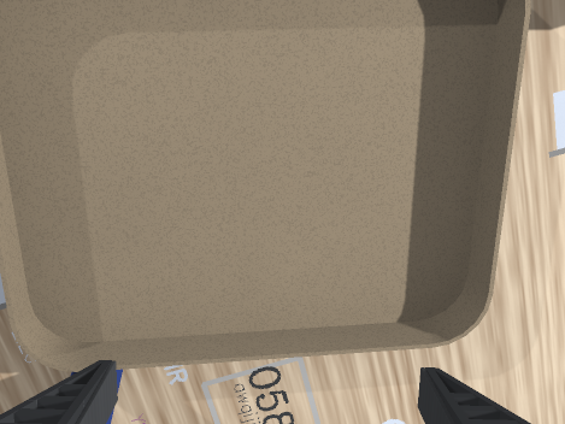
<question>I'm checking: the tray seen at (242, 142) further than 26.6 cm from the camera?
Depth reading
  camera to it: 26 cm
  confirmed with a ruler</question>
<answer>No.</answer>
